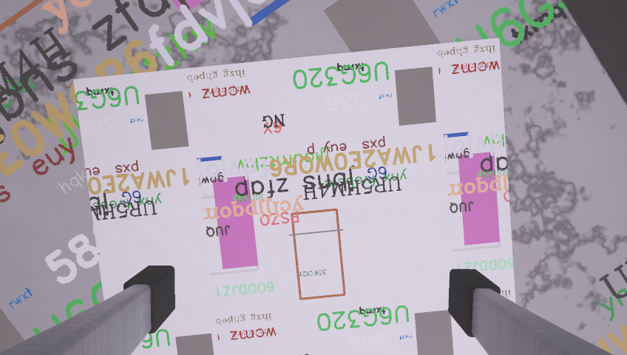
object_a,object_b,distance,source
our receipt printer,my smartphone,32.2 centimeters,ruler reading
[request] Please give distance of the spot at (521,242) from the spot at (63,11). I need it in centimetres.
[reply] 25.5
